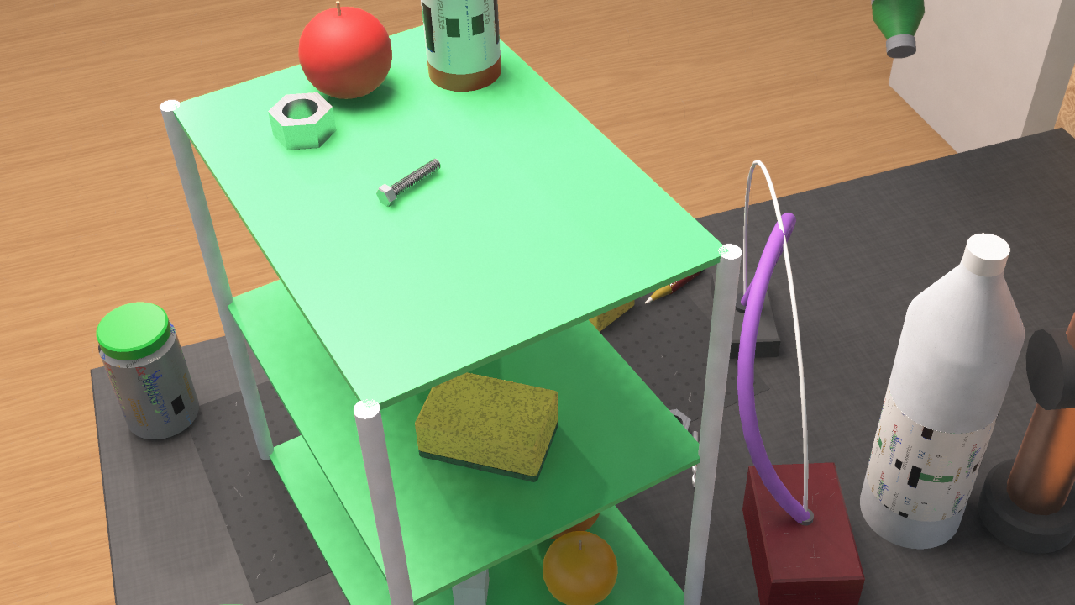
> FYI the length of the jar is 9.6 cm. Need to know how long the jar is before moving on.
9.6 cm.
